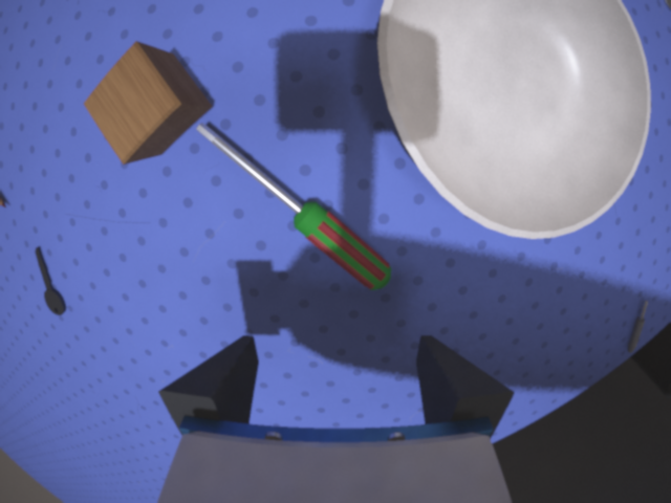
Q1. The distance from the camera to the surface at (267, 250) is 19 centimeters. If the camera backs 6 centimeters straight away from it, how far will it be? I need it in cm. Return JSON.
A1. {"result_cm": 25}

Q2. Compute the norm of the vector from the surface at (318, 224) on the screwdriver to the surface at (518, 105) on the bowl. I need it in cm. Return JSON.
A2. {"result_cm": 13.2}

